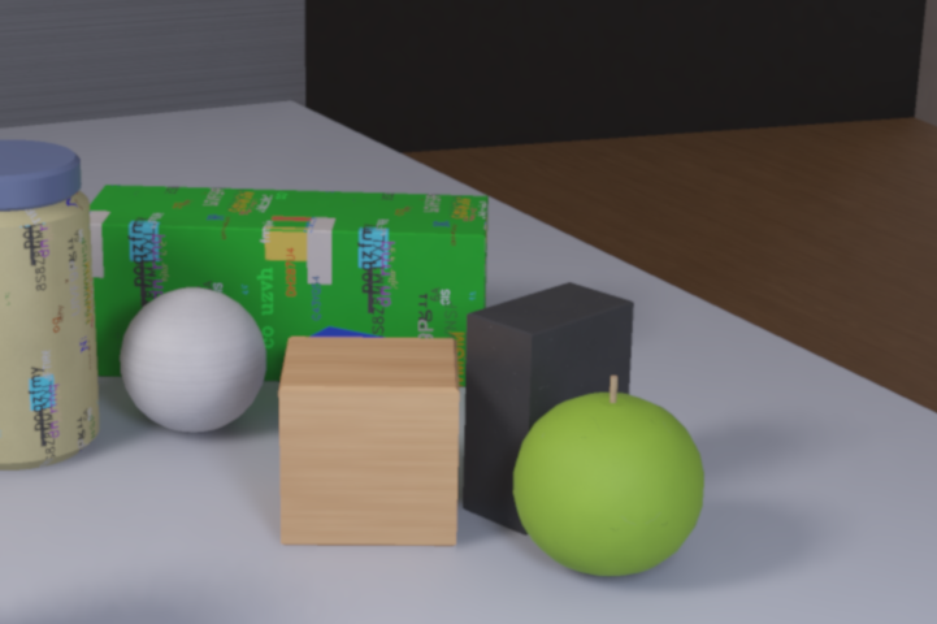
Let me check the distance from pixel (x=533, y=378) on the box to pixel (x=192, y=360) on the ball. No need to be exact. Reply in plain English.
Just about 17 cm.
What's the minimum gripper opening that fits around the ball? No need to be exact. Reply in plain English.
Roughly 6 cm.
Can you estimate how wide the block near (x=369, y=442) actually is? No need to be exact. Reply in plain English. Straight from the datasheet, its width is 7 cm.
It's 7 cm.
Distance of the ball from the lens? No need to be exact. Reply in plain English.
The camera is 86 cm from the ball.
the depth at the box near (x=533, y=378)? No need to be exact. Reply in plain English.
It's 78 cm away.
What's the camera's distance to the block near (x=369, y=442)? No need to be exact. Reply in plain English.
Depth: 77 cm.
